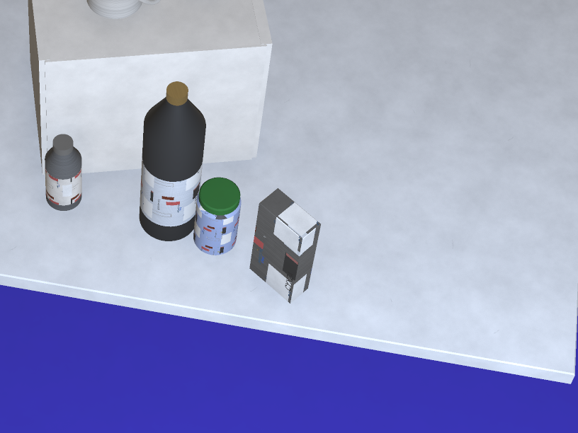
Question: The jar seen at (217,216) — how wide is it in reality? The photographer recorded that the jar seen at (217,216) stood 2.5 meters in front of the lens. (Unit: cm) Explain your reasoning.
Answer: Depth = 250.0 cm, as given
Edges: (195, 213), (238, 218)
Apparent size = √((238 − 195)² + (218 − 213)²) = 43 px
Focal length ≈ 1700 px
Real size = depth × apparent size / focal length = 250.0 × 43 / 1700 = 6.3 cm
